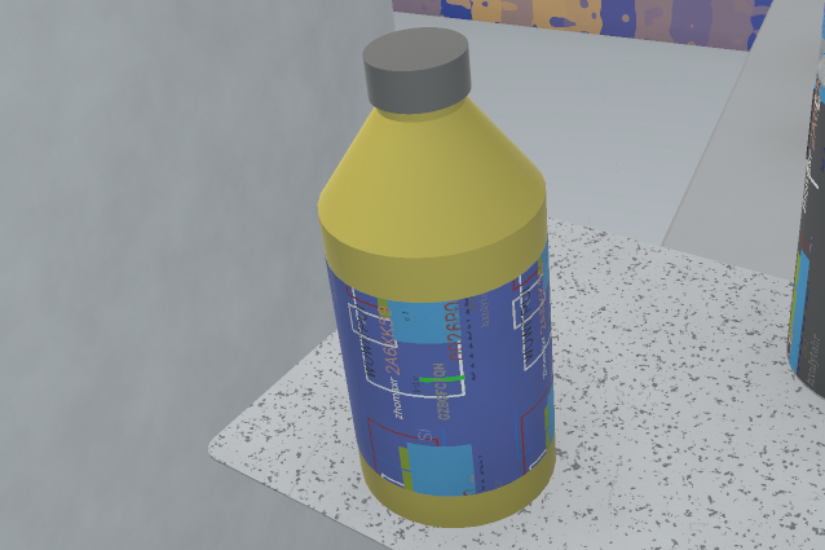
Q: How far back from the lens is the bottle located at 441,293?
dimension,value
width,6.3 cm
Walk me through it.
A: Real span = 6.3 cm (from the question)
Opposite edges: (330, 282), (549, 272)
Span in pixels = √((549 − 330)² + (282 − 272)²) = 219 px
Focal length ≈ 1100 px
Depth = focal length × real span / span in pixels = 1100 × 6.3 / 219 = 31.6 cm
